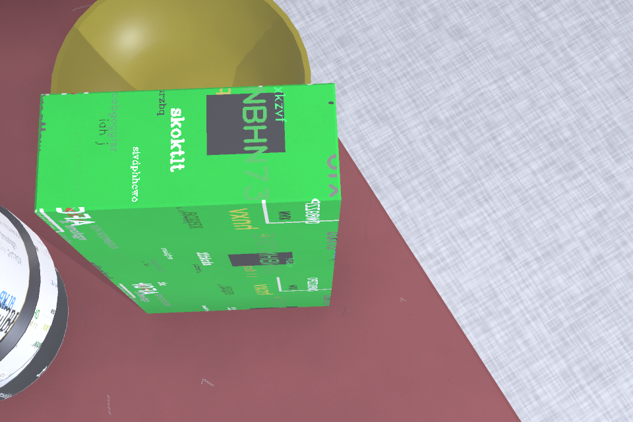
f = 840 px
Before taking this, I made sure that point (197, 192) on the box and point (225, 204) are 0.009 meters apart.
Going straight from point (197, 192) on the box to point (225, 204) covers 0.009 meters.
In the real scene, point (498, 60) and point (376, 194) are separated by 0.326 meters, point to point.
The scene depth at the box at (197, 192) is 0.246 meters.
